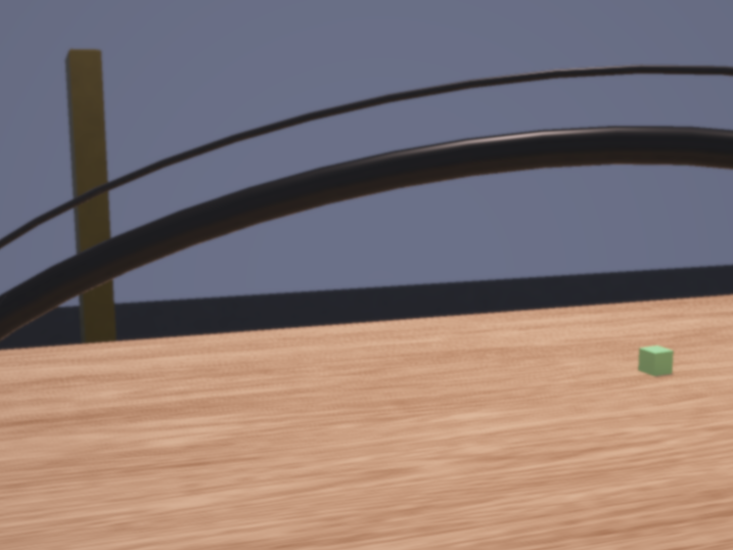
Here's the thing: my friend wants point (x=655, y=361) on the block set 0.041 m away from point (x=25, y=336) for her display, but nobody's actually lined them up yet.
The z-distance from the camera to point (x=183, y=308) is 4.538 m.
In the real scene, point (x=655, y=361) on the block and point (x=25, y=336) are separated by 3.654 m, point to point.
